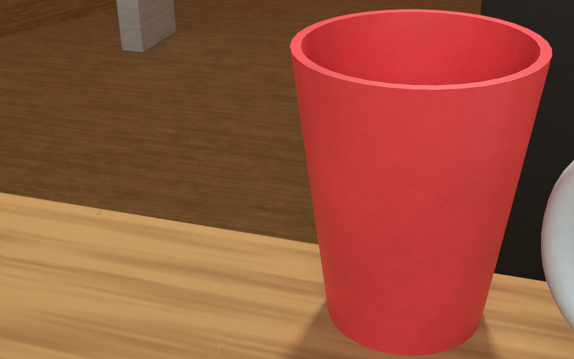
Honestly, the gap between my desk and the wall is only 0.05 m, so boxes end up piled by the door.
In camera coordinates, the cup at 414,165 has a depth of 0.21 m.
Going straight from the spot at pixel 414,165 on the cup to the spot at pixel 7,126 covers 2.54 m.
